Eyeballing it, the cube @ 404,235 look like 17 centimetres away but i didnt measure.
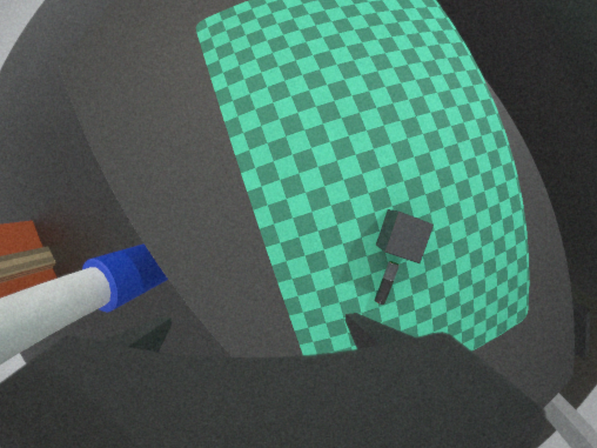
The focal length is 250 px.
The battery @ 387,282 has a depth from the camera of 27.3 centimetres.
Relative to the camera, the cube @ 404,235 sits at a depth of 23.8 centimetres.
